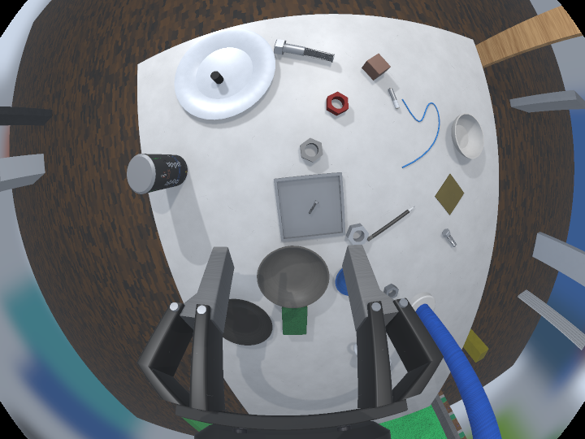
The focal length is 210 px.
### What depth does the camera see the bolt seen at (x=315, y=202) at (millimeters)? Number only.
401

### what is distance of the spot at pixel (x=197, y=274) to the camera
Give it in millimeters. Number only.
453

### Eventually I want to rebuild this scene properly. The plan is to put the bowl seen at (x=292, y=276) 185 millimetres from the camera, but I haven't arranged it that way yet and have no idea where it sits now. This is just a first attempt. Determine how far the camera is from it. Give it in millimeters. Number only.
447

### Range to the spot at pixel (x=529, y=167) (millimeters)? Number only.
1164

